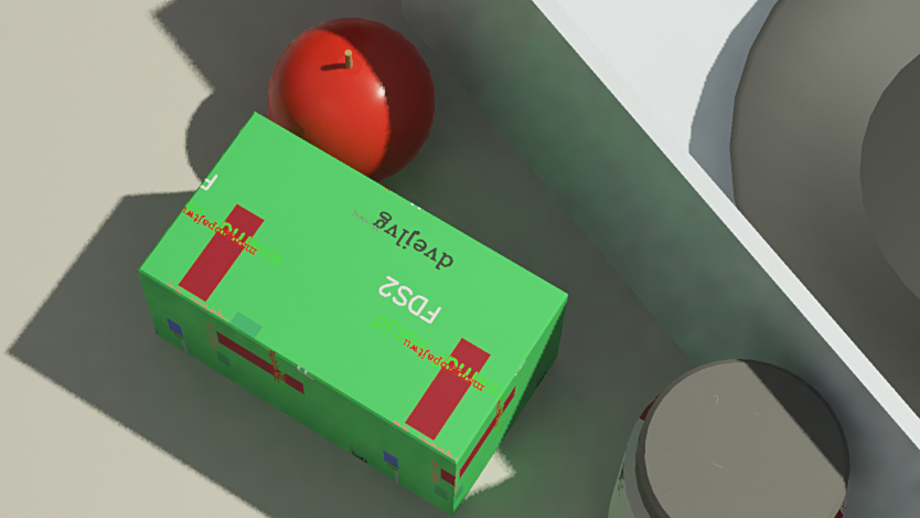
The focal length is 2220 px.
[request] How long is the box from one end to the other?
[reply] ~14.2 cm.
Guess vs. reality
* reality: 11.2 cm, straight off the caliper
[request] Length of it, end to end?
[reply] 11.2 cm.
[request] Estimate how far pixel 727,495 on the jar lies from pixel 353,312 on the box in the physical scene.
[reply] ~11.5 cm.
